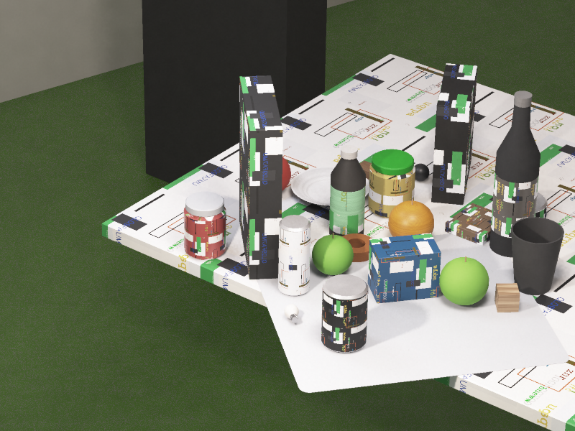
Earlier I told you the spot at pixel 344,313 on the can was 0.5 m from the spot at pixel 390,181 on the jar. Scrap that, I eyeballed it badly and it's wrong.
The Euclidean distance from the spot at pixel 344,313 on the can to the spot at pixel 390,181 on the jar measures 0.44 m.
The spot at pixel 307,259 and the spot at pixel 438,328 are 0.25 m apart.
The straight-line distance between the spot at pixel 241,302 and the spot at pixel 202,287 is 0.12 m.
